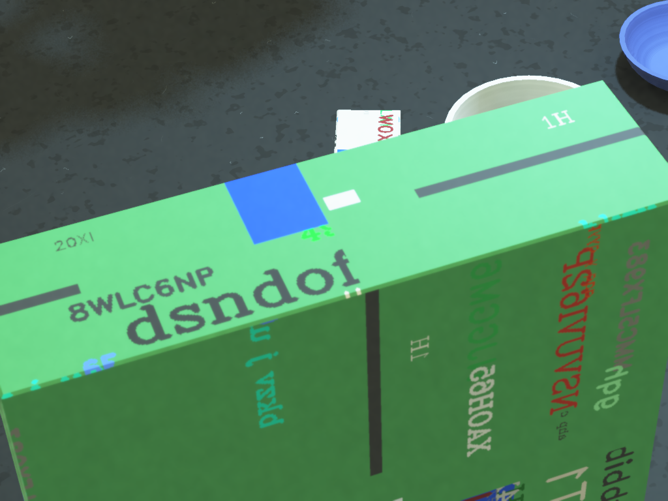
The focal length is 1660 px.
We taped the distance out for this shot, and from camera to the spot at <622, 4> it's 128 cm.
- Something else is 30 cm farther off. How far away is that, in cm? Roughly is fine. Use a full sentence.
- It works out to 158 cm.
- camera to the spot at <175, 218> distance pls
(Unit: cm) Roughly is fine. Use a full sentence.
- The camera is separated from the spot at <175, 218> by 59 cm.
